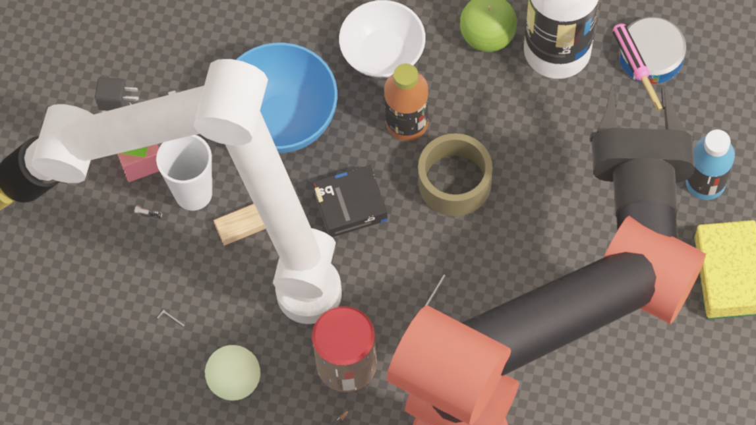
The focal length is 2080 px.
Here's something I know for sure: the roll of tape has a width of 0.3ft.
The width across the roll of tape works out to 0.3ft.
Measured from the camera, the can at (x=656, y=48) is 8.9ft away.
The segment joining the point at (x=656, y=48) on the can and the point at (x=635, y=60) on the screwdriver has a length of 0.7ft.
